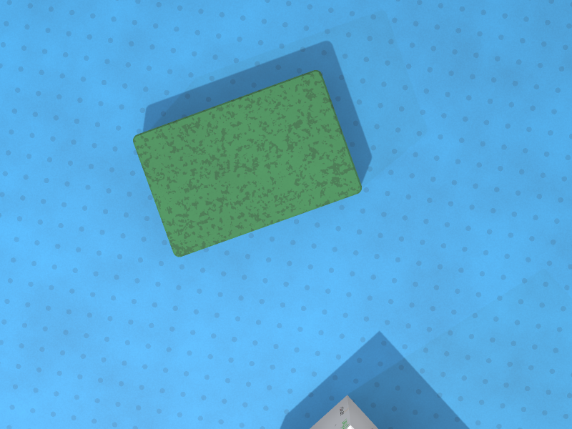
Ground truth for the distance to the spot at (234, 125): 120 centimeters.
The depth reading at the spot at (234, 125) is 120 centimeters.
